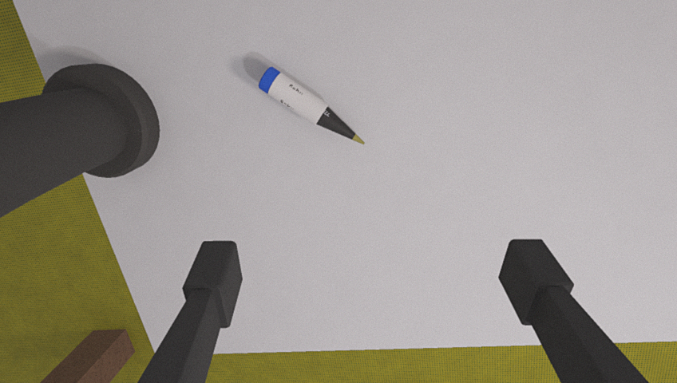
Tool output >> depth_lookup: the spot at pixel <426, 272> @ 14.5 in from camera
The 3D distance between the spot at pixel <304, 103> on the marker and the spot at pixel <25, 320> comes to 77.3 in.
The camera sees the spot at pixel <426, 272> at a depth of 14.5 in.
